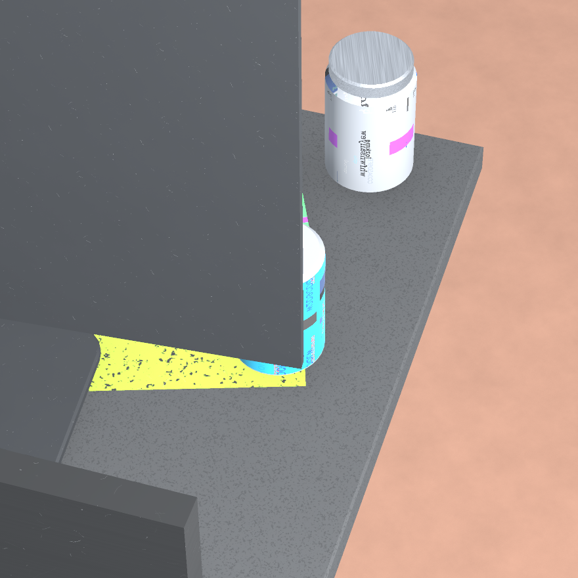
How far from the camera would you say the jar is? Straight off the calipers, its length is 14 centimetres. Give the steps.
Real size = 14.0 cm (from the question)
Edges: (369, 192), (371, 31)
Apparent size = sqrt((371 - 369)^2 + (192 - 31)^2) = 161 px
Focal length ≈ 2170 px
Distance from the camera = focal length * real size / apparent size = 2170 * 14.0 / 161 = 188.7 cm
